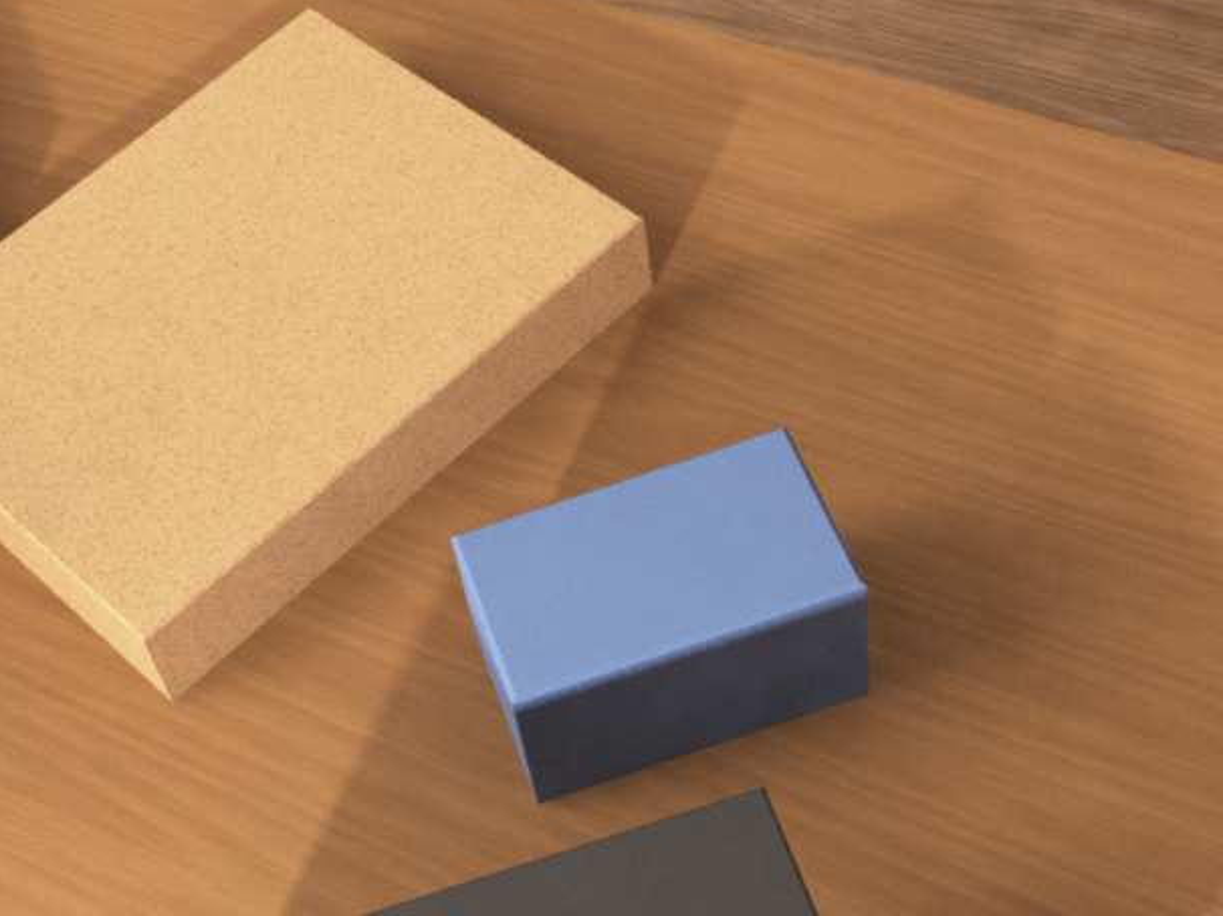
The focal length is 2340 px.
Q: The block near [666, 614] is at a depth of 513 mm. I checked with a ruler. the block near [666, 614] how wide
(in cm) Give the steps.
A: Depth = 51.3 cm (your figure)
Edges: (491, 672), (849, 552)
Size in pixels = sqrt((849 - 491)^2 + (672 - 552)^2) = 378 px
Real size = depth * size in pixels / focal length = 51.3 * 378 / 2340 = 8.3 cm
